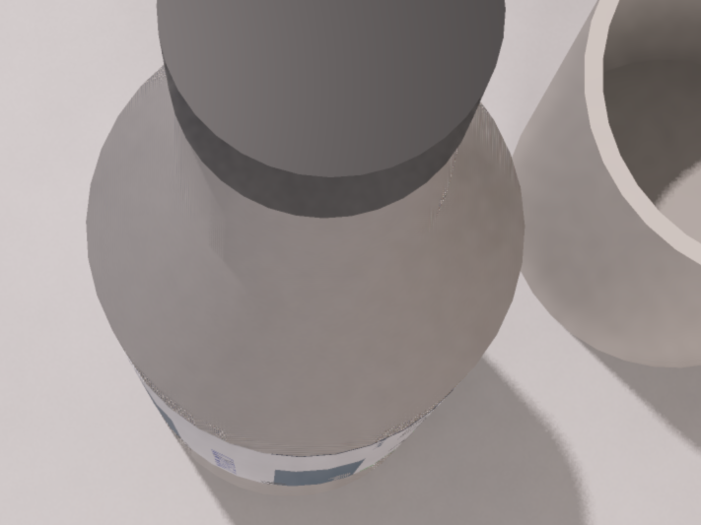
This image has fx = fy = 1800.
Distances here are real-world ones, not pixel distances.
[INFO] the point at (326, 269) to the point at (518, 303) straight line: 7.7 inches
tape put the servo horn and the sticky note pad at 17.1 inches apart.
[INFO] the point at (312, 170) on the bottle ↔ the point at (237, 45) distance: 0.5 inches
